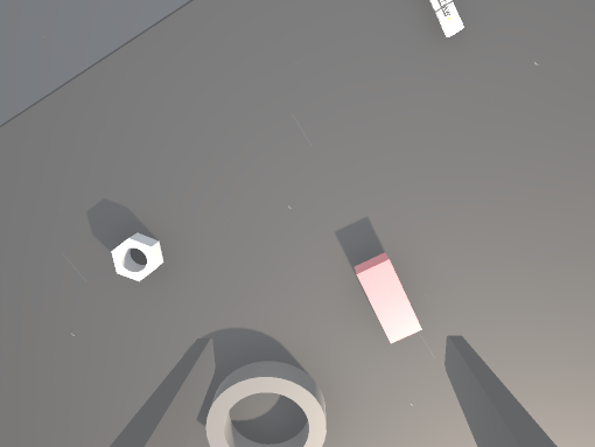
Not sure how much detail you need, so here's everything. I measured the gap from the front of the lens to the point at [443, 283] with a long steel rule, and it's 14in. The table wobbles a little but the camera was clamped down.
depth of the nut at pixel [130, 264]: 13.9in
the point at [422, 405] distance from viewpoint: 15.2in
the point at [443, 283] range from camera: 14in
